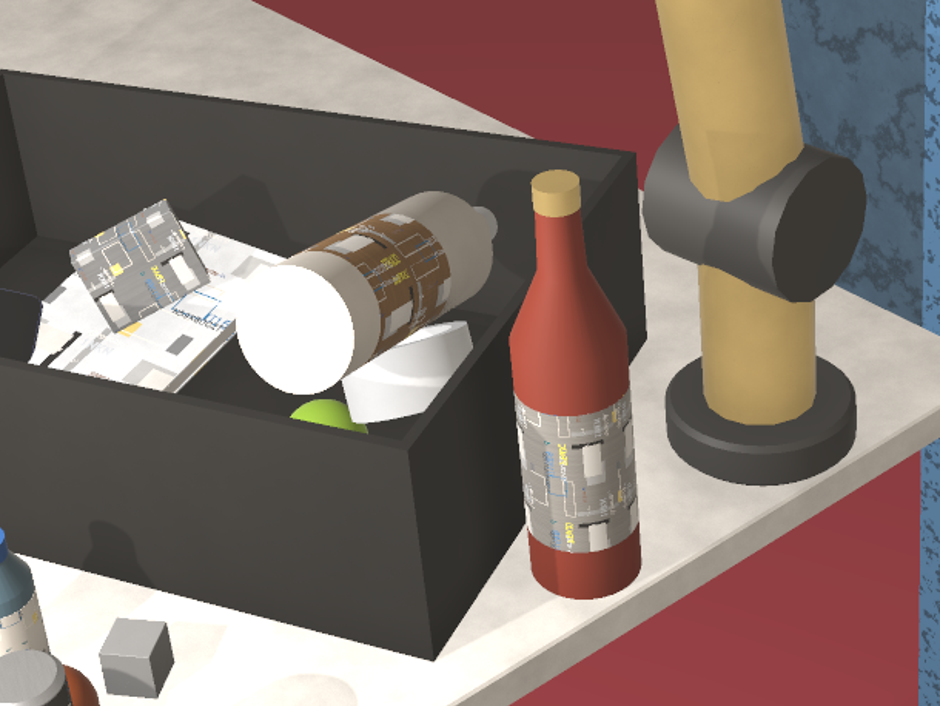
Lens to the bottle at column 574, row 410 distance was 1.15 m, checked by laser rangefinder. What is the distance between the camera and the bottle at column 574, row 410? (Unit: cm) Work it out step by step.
Depth: about 115.0 cm (your figure)
No estimate is needed, so the answer is 115.0 cm.
